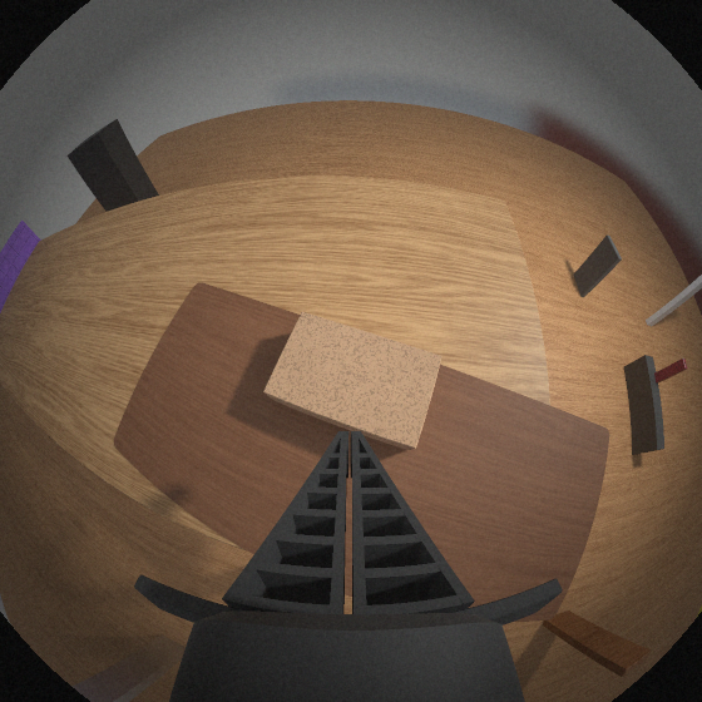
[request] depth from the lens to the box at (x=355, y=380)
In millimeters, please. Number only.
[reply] 243
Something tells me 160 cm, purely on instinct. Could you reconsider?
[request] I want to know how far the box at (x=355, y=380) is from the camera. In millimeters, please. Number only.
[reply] 243
